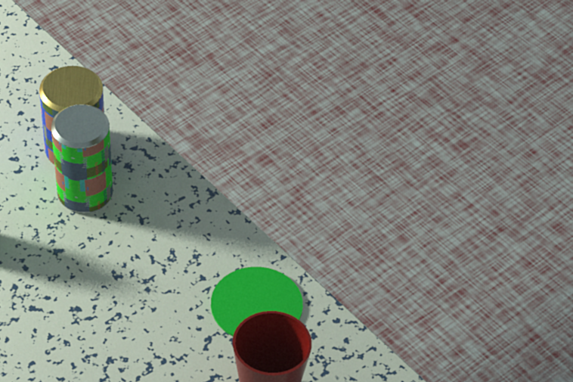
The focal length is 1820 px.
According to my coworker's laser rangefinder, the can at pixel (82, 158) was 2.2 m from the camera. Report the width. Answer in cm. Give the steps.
Distance = 220.0 cm, as given
Opposite edges: (54, 159), (110, 157)
Size in pixels = sqrt((110 - 54)**2 + (159 - 157)**2) = 56 px
Real size = distance * size in pixels / focal length = 220.0 * 56 / 1820 = 6.8 cm
